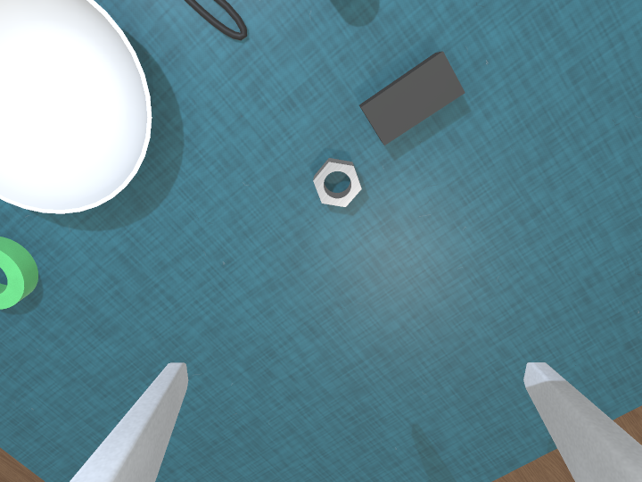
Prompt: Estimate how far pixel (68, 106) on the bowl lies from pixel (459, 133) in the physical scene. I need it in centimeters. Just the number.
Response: 29.2

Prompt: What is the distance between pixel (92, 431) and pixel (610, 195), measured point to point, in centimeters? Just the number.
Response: 51.8

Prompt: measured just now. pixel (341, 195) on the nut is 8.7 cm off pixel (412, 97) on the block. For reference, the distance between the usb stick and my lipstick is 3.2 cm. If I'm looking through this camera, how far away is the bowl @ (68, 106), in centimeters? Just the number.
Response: 32.7

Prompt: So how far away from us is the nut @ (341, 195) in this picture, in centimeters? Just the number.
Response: 34

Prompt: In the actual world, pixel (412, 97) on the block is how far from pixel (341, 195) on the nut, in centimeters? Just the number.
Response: 8.7

